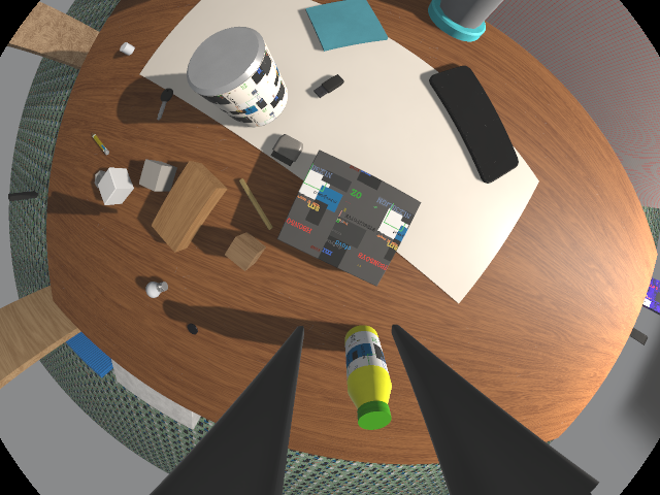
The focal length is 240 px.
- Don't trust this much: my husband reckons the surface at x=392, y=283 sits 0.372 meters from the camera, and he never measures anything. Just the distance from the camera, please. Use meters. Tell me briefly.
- 0.287 meters from the camera.
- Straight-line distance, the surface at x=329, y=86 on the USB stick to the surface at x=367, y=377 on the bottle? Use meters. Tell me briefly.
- I'd say 0.316 meters.
